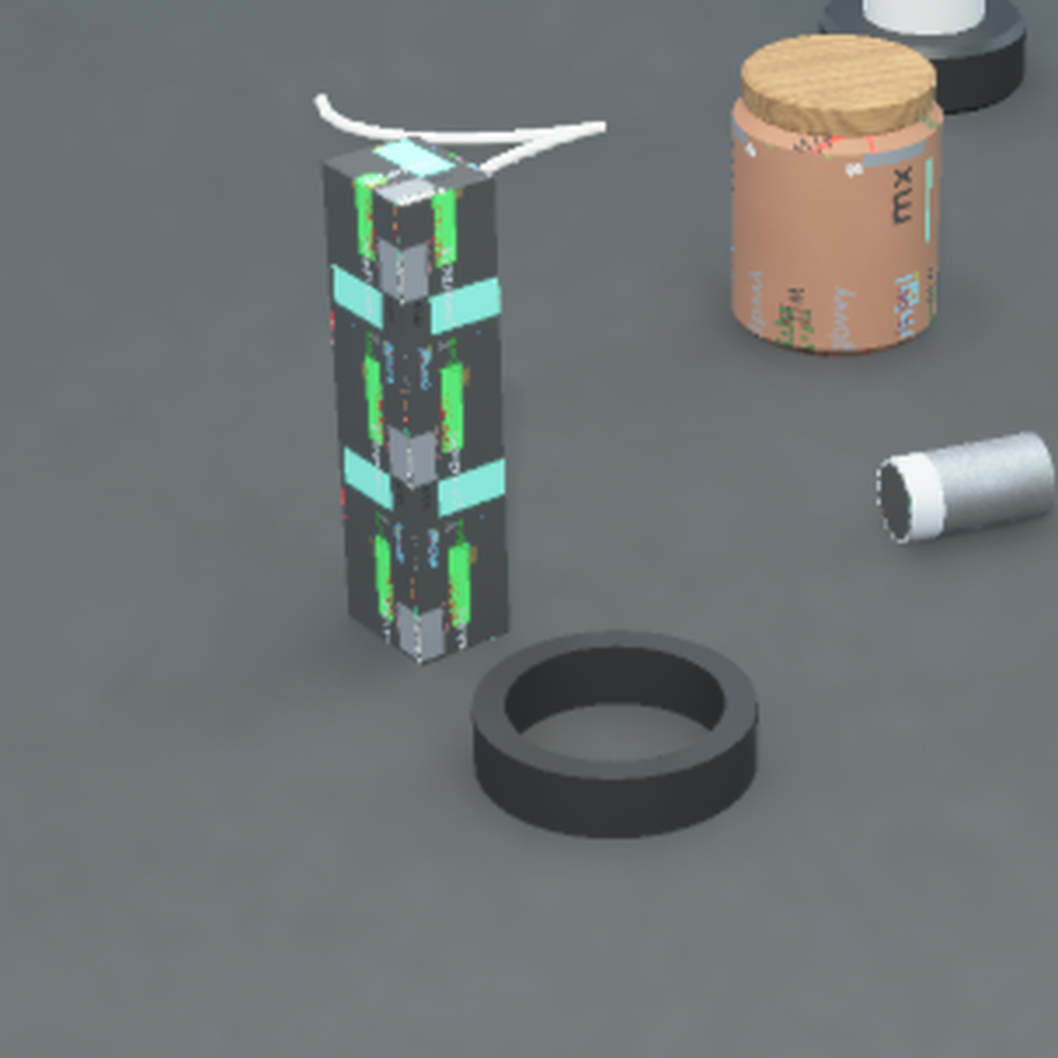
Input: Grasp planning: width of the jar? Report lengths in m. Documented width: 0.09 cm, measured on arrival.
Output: About 0.09 m, going by the photo. Is 0.09 cm a typo?
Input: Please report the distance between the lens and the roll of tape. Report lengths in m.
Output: 1.21 m.
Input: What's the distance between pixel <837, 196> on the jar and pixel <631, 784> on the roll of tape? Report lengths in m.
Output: 0.38 m.
